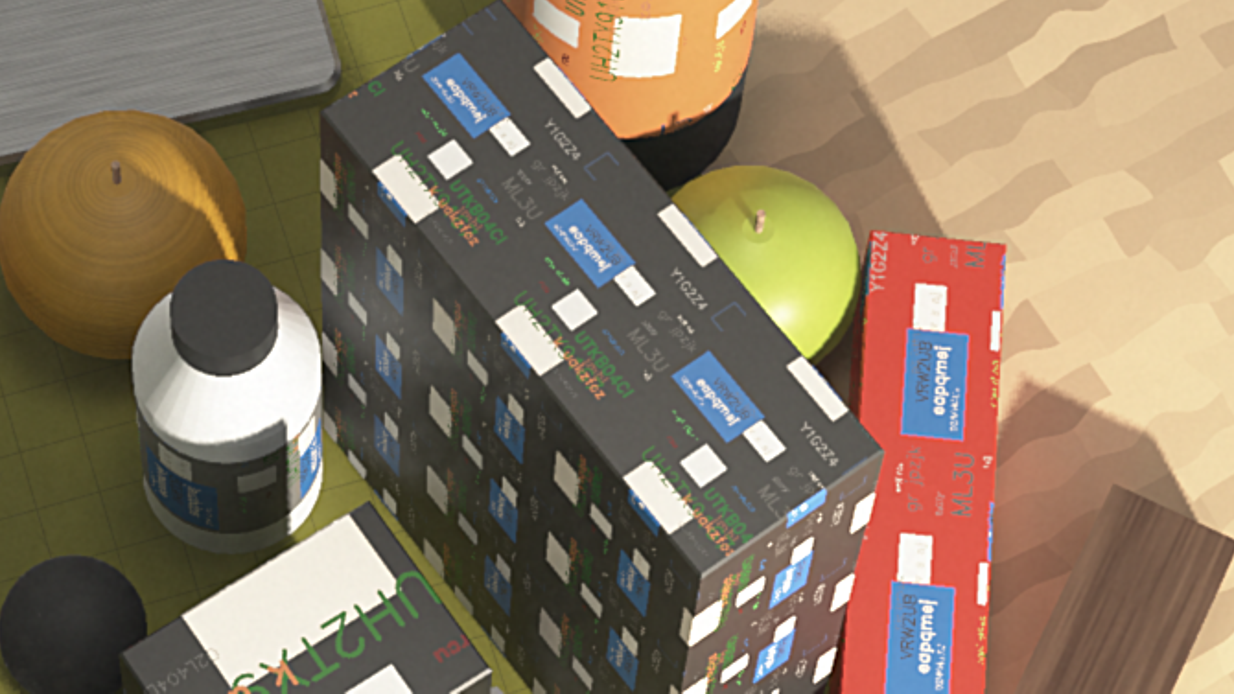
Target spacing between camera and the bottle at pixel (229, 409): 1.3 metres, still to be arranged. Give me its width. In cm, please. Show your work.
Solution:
Distance ≈ 126.3 cm
Opposite edges: (136, 410), (320, 402)
Apparent size = √((320 - 136)² + (410 - 402)²) = 184 px
Focal length ≈ 4500 px
Real size = distance × apparent size / focal length = 126.3 × 184 / 4500 = 5.2 cm
